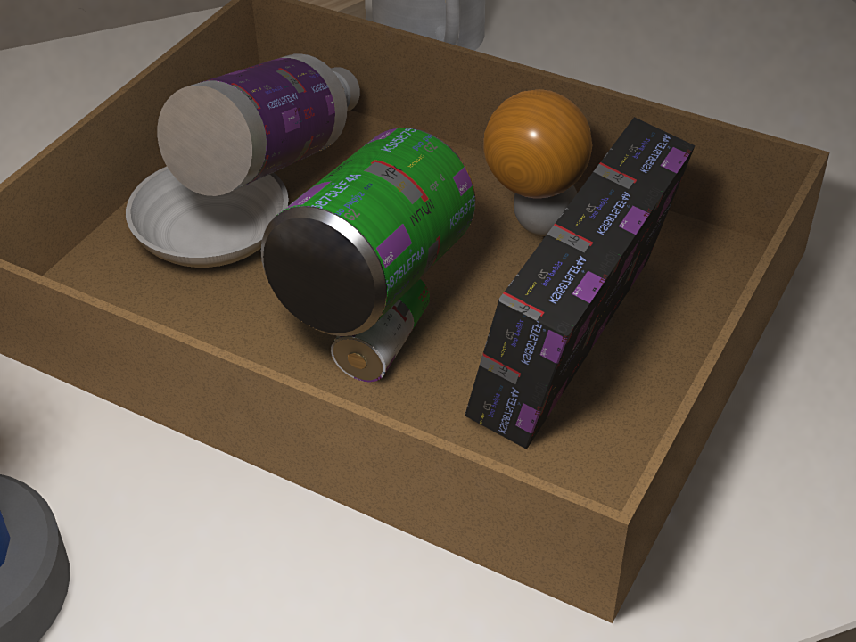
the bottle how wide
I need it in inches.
2.4 inches
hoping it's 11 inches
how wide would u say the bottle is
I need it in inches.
2.4 inches
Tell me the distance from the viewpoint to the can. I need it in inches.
25.3 inches
